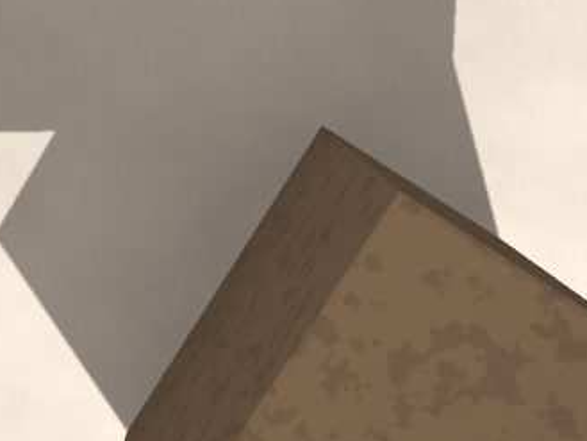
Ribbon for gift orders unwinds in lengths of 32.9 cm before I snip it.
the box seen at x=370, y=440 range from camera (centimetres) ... 12.2
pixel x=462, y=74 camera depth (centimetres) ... 20.6
